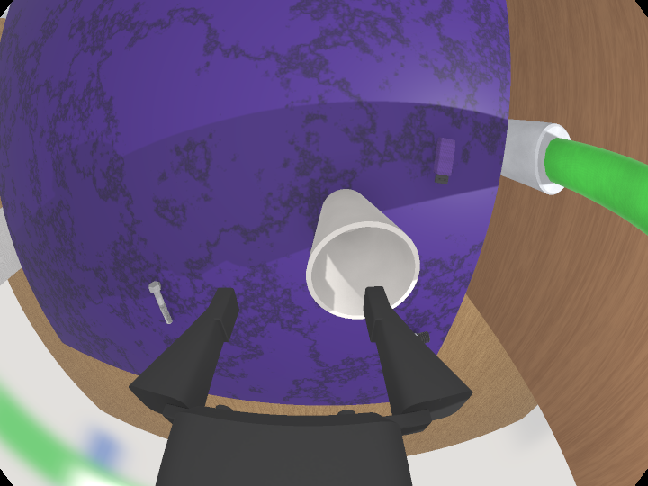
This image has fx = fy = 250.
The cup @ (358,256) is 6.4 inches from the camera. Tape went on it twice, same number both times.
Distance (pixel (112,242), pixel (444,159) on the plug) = 12.8 inches
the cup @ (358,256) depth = 6.4 inches
